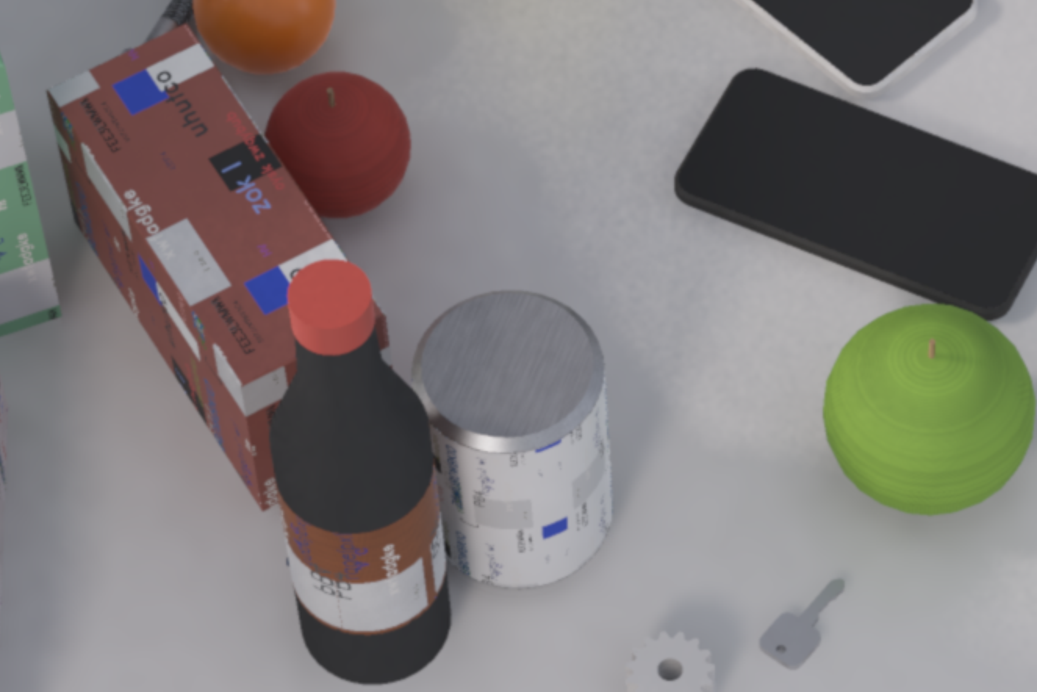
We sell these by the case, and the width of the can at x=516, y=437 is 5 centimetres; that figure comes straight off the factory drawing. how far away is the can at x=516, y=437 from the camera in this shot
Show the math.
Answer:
Real span = 5.0 cm (given)
Endpoints: (431, 444), (608, 433)
Span in the image = sqrt((608 - 431)^2 + (444 - 433)^2) = 177 px
Focal length ≈ 4860 px
Distance = focal length * real span / span in the image = 4860 * 5.0 / 177 = 137.3 cm
